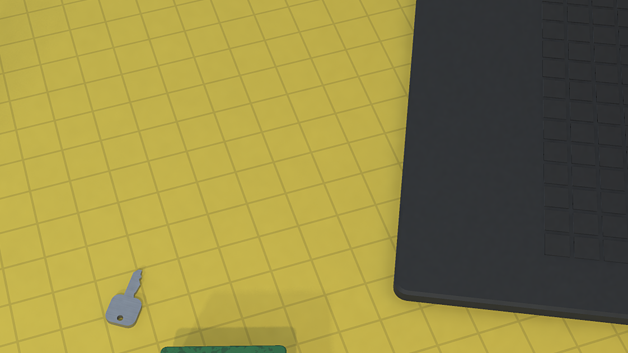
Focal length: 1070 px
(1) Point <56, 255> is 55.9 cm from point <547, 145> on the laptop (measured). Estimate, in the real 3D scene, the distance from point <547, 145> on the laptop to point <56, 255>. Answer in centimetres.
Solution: 55.9 cm.
